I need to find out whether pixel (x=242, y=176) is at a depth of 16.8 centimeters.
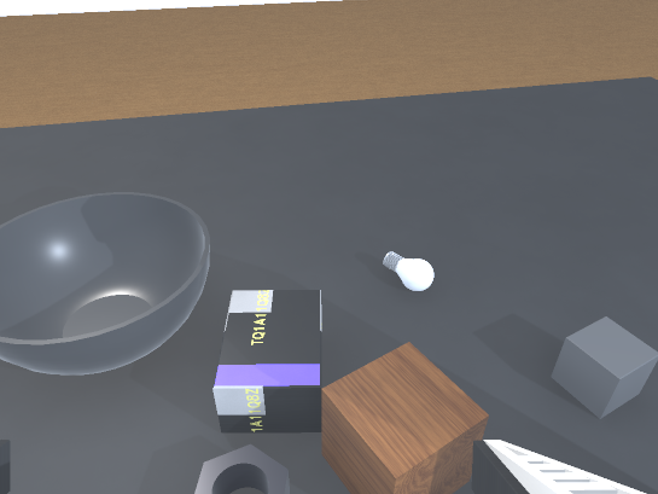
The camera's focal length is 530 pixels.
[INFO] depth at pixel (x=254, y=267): 38.6 centimeters.
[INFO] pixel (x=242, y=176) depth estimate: 49.5 centimeters.
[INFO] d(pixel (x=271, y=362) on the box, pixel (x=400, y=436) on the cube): 7.8 centimeters.
